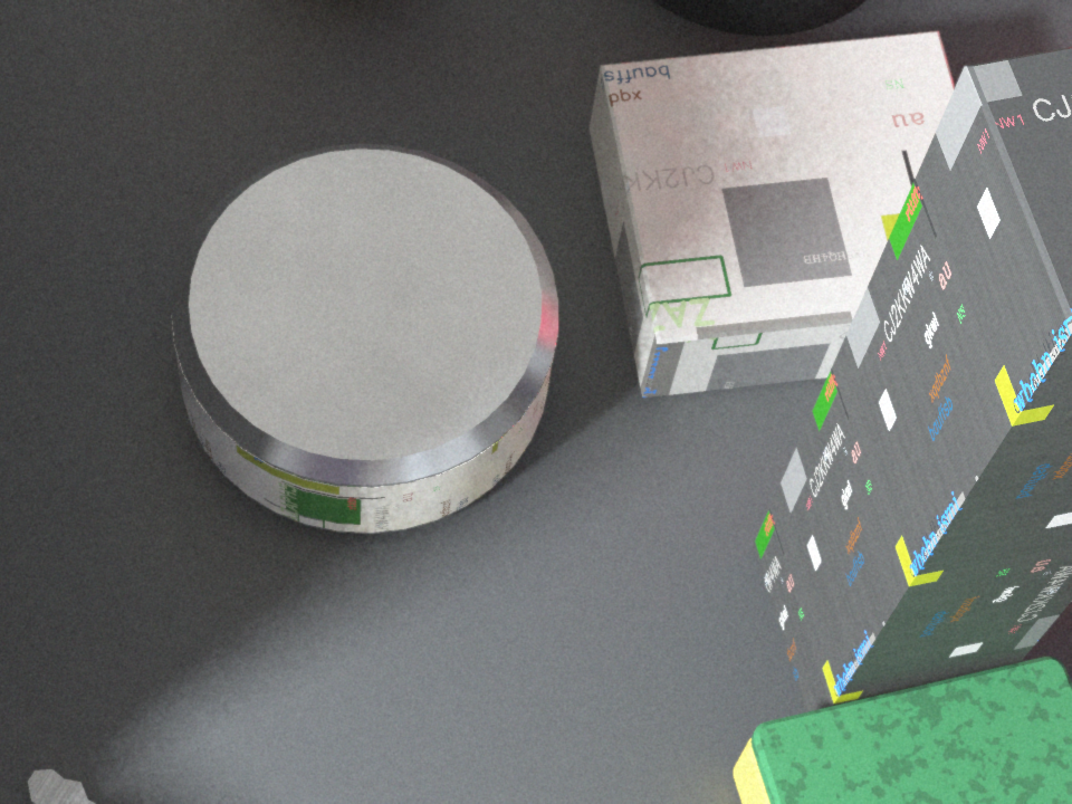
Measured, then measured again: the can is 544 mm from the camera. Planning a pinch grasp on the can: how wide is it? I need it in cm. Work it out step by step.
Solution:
Distance = 54.4 cm, as given
Edges: (173, 338), (556, 338)
Apparent span = 556 - 173 = 383 px
Focal length ~ 2190 px
Real span = distance * apparent span / focal length = 54.4 * 383 / 2190 = 9.5 cm
